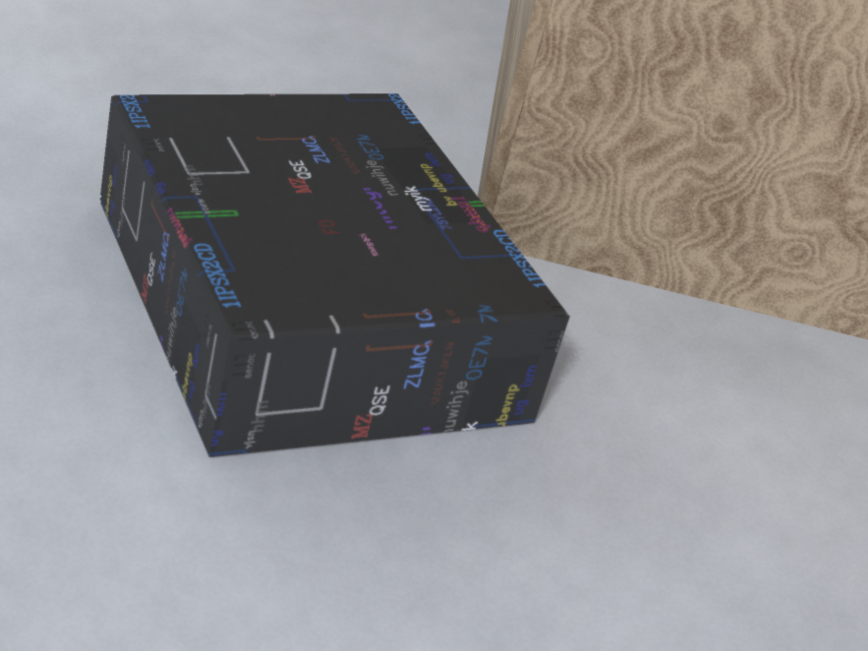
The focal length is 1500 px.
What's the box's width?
8.1 centimetres.
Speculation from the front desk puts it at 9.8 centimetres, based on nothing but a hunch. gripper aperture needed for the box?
8.1 centimetres.
